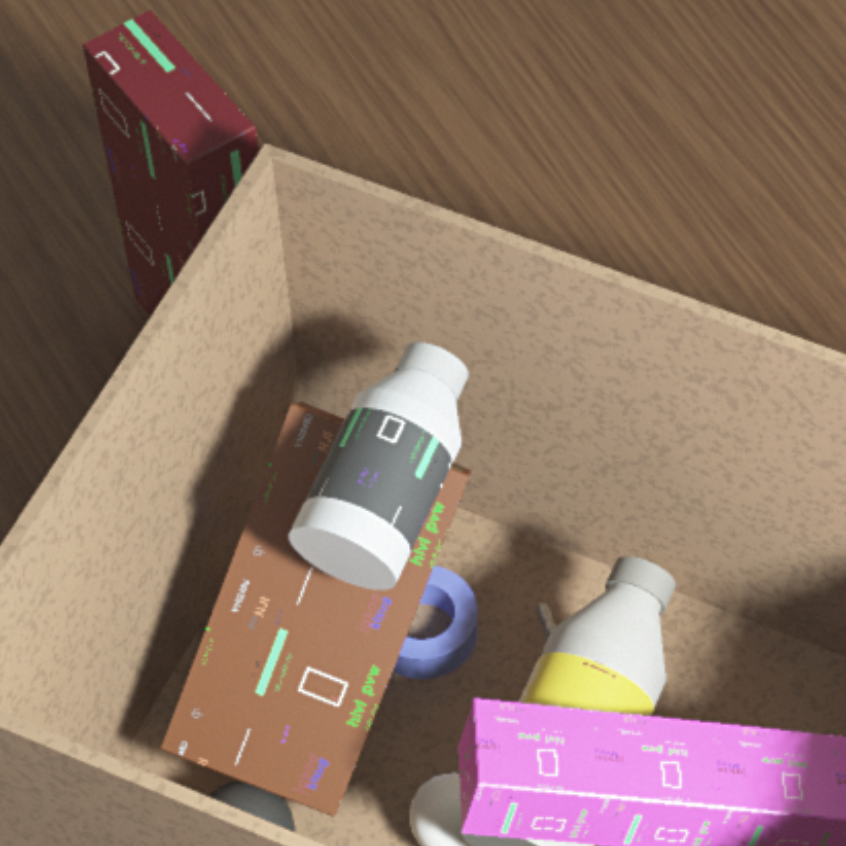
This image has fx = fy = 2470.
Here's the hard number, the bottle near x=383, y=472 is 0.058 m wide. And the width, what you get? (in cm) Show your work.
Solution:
Physical size ≈ 5.8 cm (given)
There's nothing to calculate: the width is 5.8 cm.
